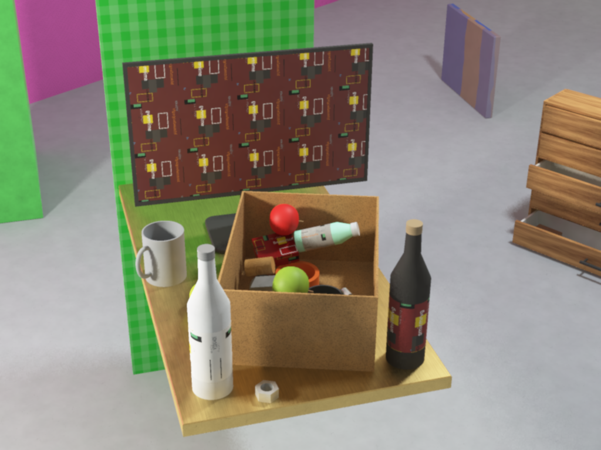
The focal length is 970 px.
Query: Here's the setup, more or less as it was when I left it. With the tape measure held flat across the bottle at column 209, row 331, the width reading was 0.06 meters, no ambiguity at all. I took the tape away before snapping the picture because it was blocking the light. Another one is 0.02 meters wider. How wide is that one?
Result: 0.08 meters.
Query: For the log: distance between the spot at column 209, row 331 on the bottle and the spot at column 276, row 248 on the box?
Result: 0.35 meters.
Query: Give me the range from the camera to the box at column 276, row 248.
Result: 1.71 meters.
